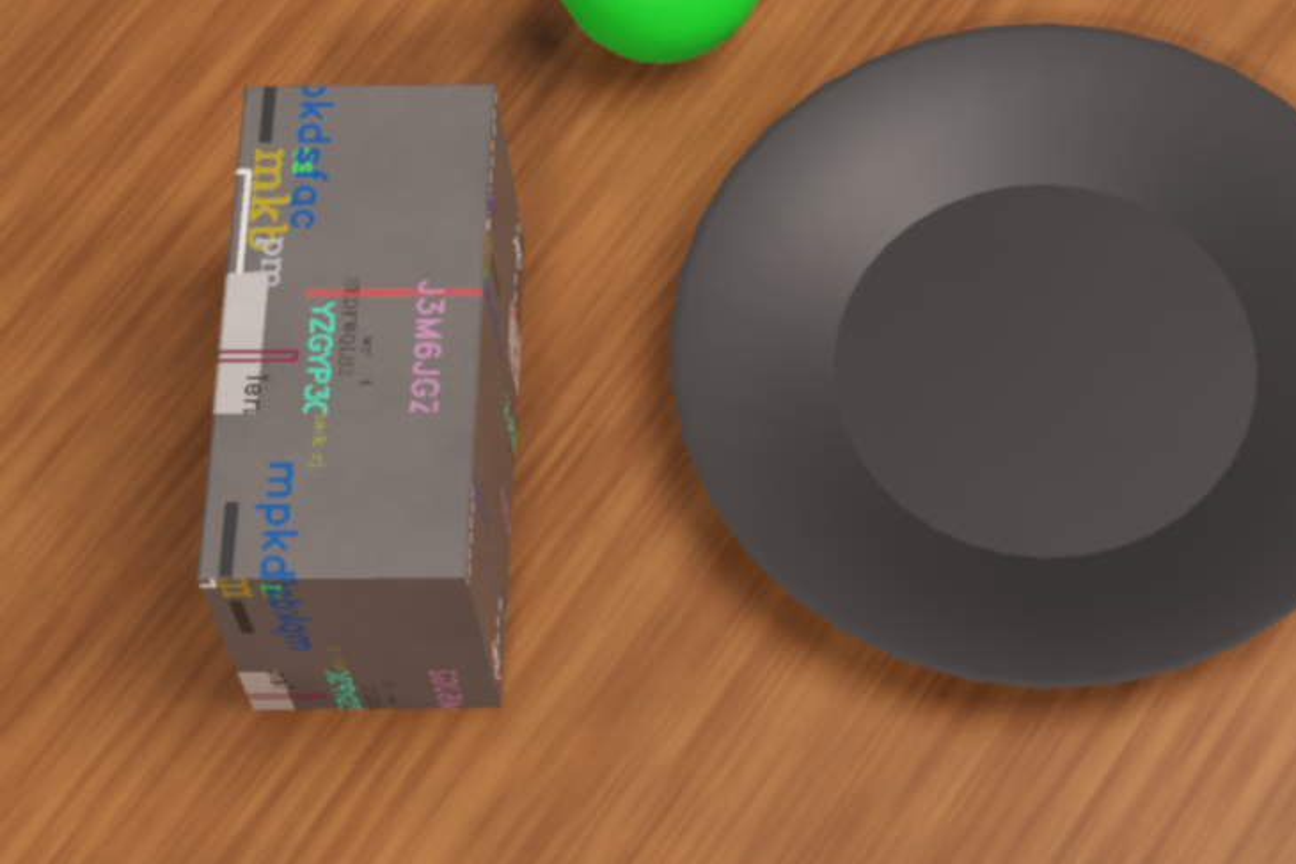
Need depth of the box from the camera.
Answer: ~80.4 centimeters
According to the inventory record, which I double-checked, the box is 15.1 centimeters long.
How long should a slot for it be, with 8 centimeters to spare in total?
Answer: 23.1 centimeters
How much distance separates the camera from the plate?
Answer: ~89.7 centimeters
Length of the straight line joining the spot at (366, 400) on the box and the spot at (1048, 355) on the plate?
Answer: ~18.5 centimeters
